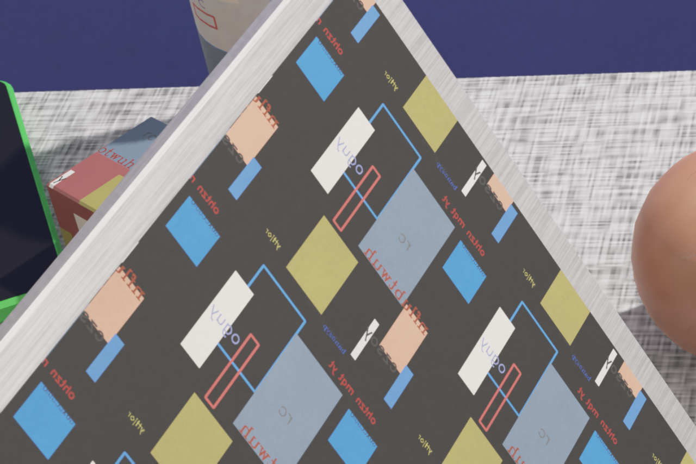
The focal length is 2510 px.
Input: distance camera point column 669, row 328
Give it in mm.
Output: Approx. 721 mm
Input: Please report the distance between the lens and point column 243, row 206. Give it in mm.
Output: Approx. 548 mm
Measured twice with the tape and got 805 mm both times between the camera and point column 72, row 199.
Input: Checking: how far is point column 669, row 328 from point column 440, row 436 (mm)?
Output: Approx. 162 mm
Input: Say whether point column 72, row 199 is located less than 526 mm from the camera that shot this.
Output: No
